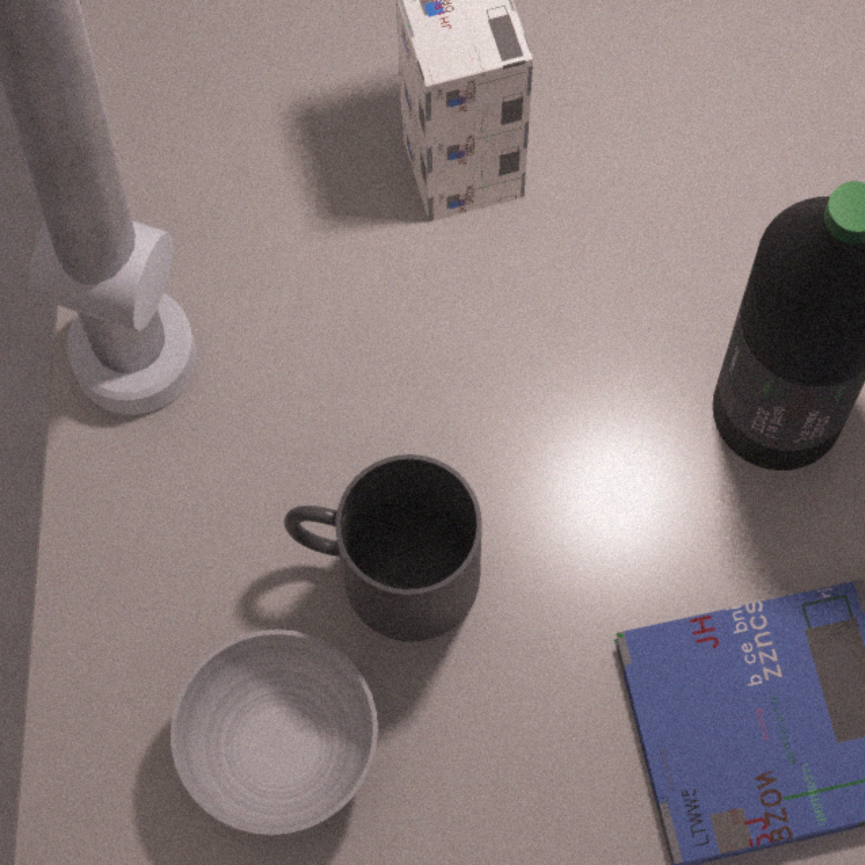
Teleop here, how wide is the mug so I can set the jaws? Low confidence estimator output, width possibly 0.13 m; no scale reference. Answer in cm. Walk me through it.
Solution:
Distance ~ 136.5 cm
Edges: (346, 591), (470, 486)
Size in pixels = sqrt((470 - 346)**2 + (591 - 486)**2) = 162 px
Focal length ~ 2230 px
Physical size = distance * size in pixels / focal length = 136.5 * 162 / 2230 = 9.9 cm
